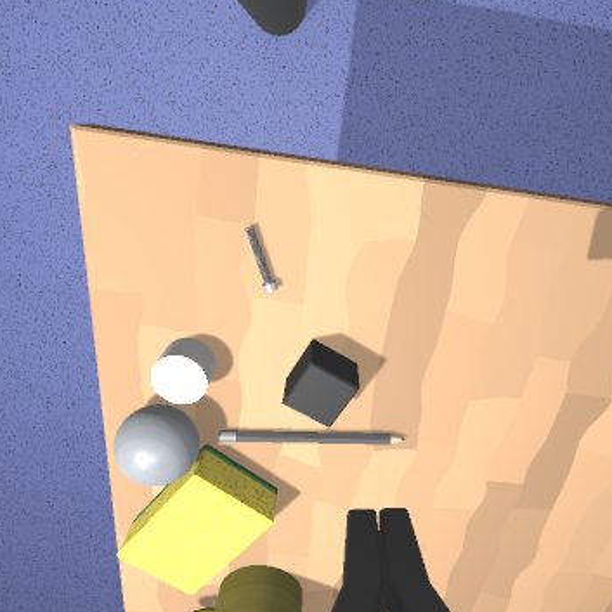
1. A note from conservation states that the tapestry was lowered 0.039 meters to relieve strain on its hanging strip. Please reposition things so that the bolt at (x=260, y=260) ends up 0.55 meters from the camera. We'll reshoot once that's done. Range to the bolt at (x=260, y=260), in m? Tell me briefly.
I'd say 0.3 meters.
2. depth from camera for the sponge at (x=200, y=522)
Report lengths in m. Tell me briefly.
Somewhere near 0.341 meters.
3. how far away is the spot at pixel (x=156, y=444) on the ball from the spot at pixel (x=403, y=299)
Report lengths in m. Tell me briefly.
0.186 meters
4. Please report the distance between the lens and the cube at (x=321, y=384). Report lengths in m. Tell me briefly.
0.296 meters from the camera.
